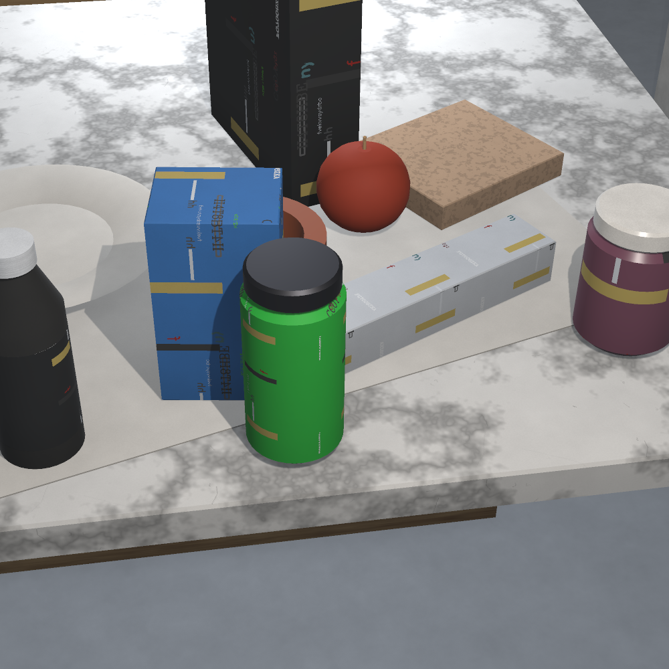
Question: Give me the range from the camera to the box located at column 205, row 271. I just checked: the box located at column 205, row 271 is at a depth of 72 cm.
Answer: 72 cm from the camera.

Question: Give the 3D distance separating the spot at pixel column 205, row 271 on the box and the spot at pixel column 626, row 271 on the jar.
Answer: Straight line: 26.7 cm.

